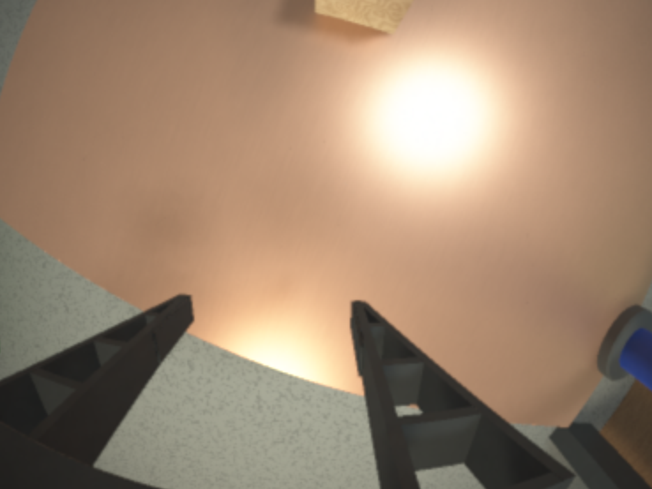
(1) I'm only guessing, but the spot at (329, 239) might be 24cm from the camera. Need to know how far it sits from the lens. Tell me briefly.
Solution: Roughly 23cm from the viewpoint.
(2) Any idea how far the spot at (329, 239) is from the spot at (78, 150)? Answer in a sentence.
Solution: I get 21cm.
